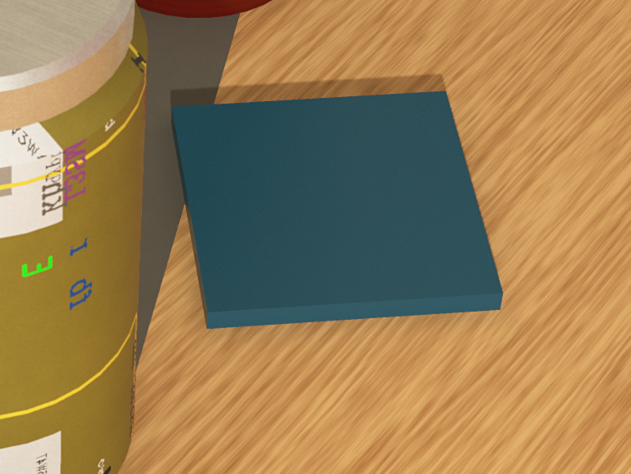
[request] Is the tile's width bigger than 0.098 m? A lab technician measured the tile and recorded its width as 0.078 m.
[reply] No.
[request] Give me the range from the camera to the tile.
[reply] 0.7 m.
